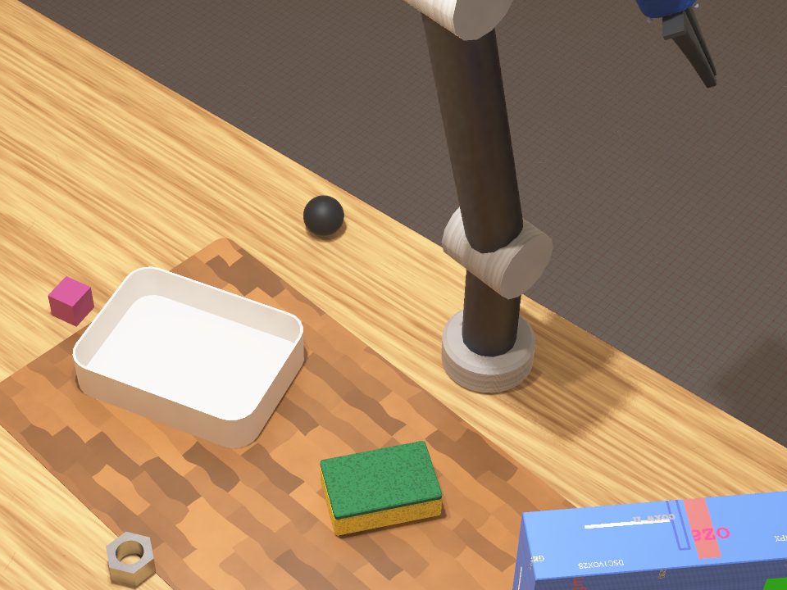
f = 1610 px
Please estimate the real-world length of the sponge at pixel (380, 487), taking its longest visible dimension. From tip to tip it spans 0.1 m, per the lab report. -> 0.1 m
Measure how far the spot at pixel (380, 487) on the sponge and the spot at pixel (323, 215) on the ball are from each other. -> 0.34 m
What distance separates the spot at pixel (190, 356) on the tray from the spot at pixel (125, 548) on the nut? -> 0.23 m
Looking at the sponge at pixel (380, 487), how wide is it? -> 0.07 m
